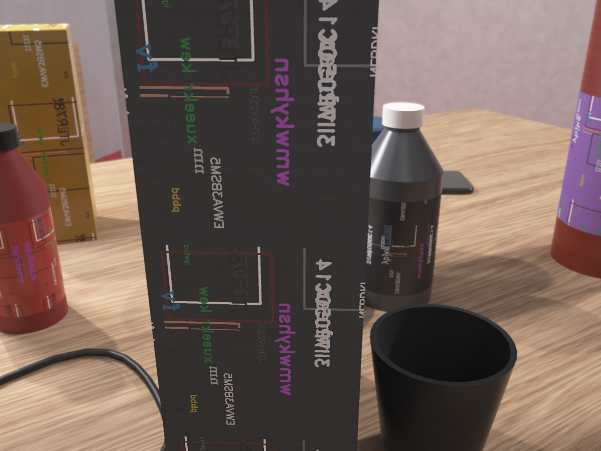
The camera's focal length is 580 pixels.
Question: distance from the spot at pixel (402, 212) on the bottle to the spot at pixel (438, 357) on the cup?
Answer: 0.13 m

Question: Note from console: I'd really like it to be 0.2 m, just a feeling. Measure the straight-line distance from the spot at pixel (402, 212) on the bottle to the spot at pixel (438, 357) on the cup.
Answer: 0.13 m

